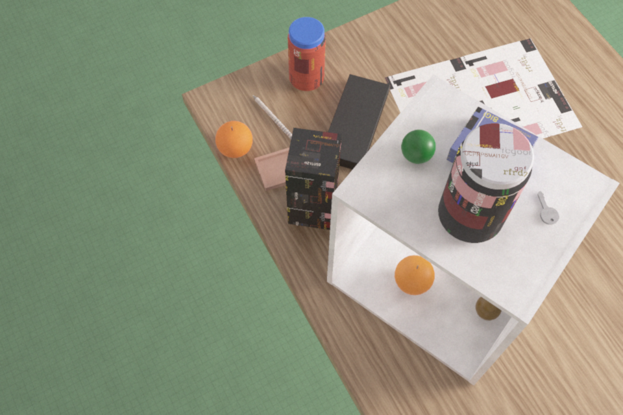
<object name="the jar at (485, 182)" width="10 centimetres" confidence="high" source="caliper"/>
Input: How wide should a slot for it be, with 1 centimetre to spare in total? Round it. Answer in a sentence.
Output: That would be 11 centimetres.
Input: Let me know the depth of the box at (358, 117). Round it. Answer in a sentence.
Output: Along the camera's viewing axis, the box at (358, 117) is 169 centimetres out.
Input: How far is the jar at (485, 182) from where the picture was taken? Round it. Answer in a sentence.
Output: The jar at (485, 182) is at a depth of 98 centimetres.
